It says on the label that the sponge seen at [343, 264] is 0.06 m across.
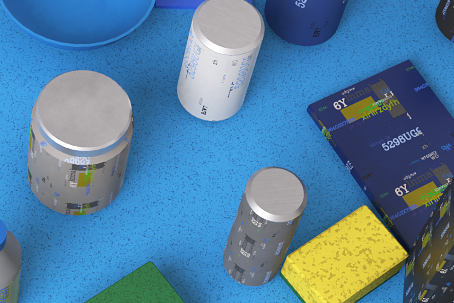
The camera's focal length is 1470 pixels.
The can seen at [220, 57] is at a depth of 1.15 m.
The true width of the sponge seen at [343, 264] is 0.06 m.
